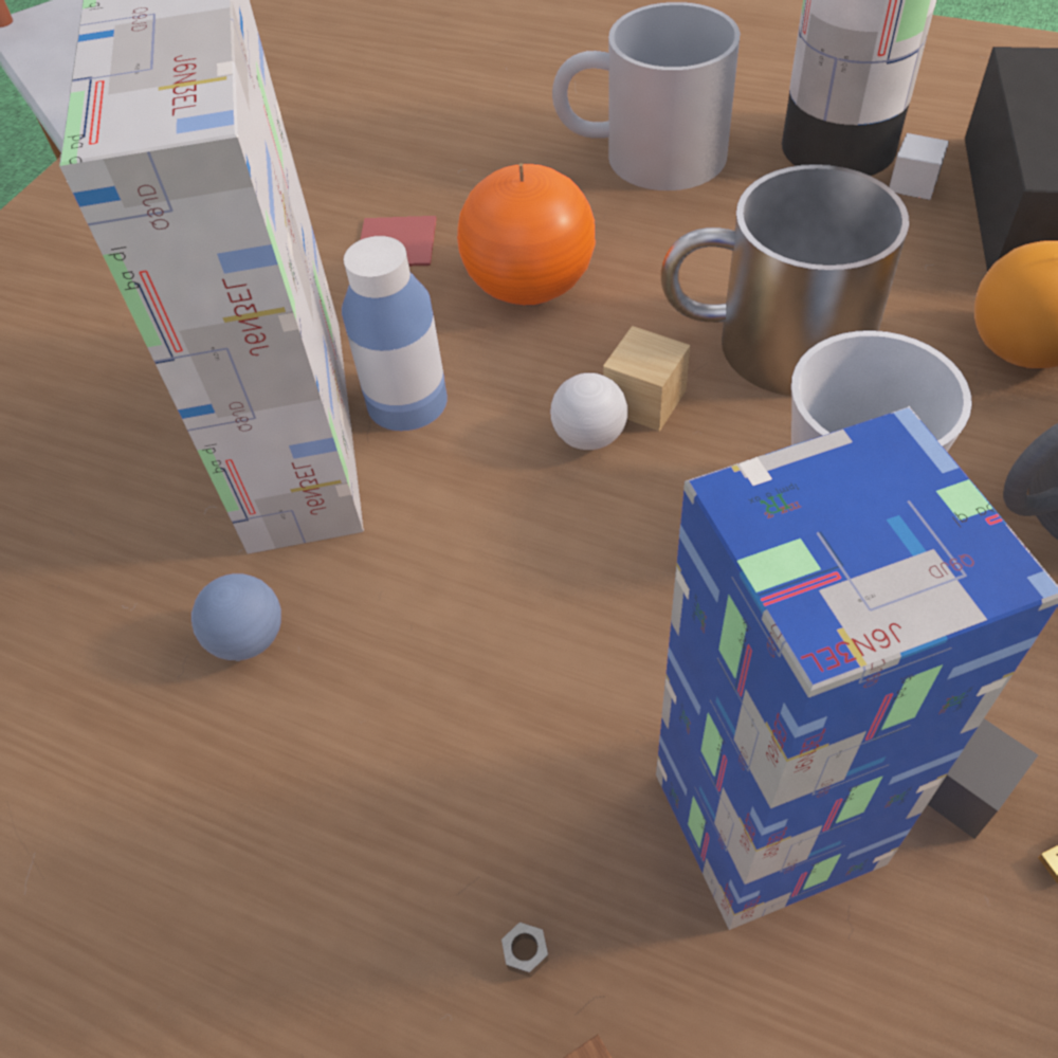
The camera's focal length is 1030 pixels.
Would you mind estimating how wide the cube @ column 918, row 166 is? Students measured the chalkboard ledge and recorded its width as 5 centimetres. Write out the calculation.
Distance ≈ 64.2 cm
Opposite edges: (897, 159), (939, 172)
Size in the image = √((939 - 897)² + (172 - 159)²) = 44 px
Actual size = distance × size in the image / focal length = 64.2 × 44 / 1030 = 2.7 cm
